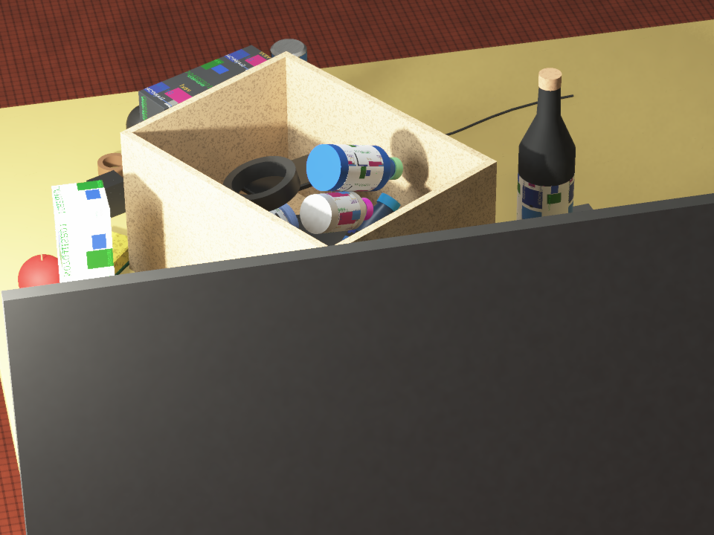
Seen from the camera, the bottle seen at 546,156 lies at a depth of 11.5 ft.
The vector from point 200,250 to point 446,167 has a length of 1.1 ft.
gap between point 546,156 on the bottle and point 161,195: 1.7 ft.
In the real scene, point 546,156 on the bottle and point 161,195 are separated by 1.7 ft, point to point.
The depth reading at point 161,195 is 11.7 ft.
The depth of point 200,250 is 11.6 ft.
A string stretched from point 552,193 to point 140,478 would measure 2.5 ft.
